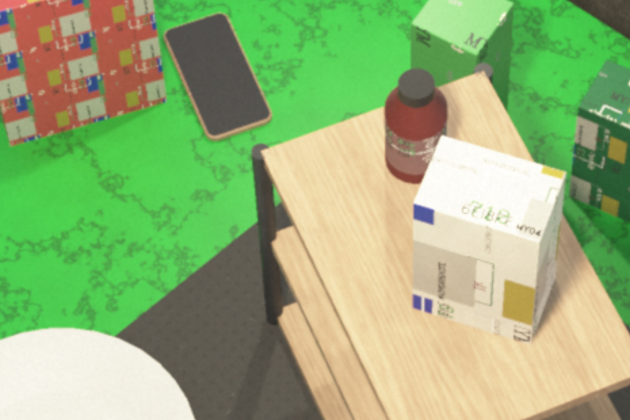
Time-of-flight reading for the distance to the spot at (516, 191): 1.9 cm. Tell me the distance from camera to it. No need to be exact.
1.9 cm can't be right. It looks like about 1.9 m.
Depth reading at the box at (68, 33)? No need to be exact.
2.3 m, roughly.
